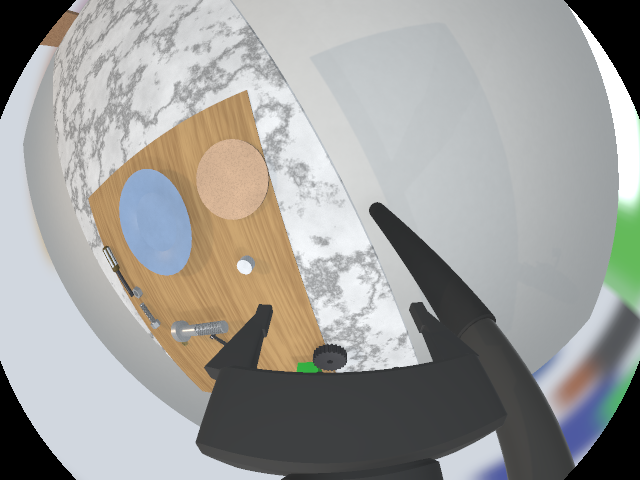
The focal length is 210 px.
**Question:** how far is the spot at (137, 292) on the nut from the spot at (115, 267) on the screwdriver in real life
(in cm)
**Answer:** 6.6

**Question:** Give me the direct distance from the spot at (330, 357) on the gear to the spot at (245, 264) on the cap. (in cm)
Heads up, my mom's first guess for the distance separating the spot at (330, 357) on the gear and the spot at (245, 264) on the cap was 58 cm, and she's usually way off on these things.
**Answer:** 19

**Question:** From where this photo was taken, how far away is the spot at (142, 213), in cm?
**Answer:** 23.3

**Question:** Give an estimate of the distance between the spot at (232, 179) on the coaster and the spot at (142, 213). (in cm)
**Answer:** 16.6

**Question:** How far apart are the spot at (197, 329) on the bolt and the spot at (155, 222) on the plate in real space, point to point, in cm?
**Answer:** 17.5

